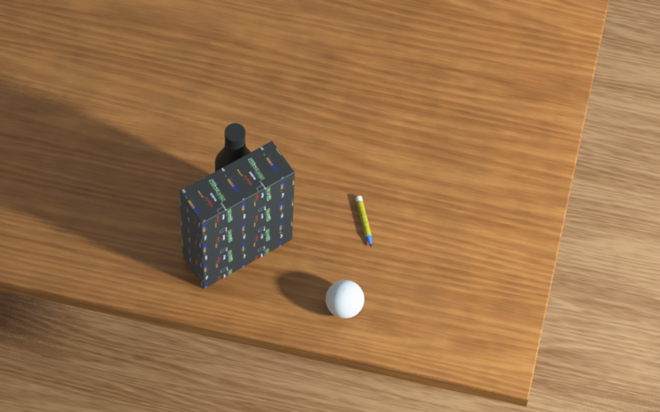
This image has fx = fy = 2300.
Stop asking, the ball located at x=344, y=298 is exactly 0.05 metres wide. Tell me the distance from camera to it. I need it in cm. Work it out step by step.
True size = 5.0 cm (your figure)
Endpoints: (326, 299), (363, 299)
Size in pixels = 363 - 326 = 37 px
Distance = focal length * true size / size in pixels = 2300 * 5.0 / 37 = 310.8 cm
